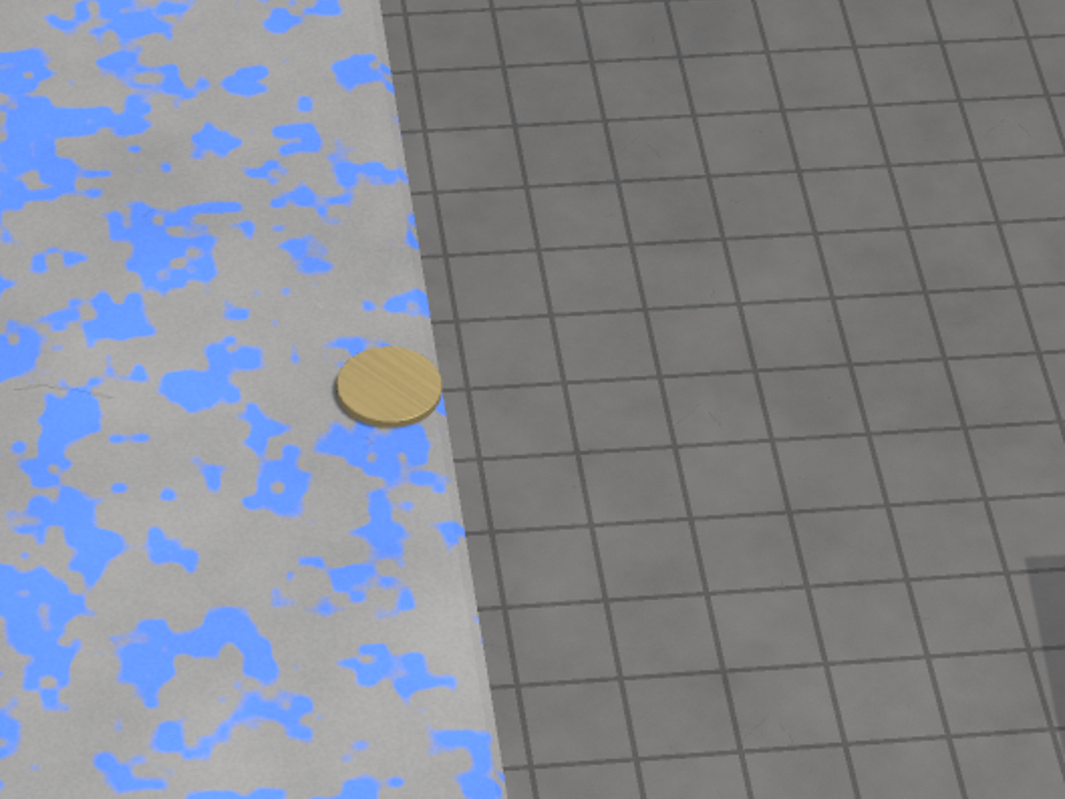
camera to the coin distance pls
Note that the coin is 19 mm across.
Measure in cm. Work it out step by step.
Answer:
Real size ≈ 1.9 cm, as given
Opposite edges: (337, 387), (441, 387)
Size in the image = 441 - 337 = 104 px
Focal length ≈ 3960 px
Depth = focal length · real size / size in the image = 3960 · 1.9 / 104 = 72.3 cm
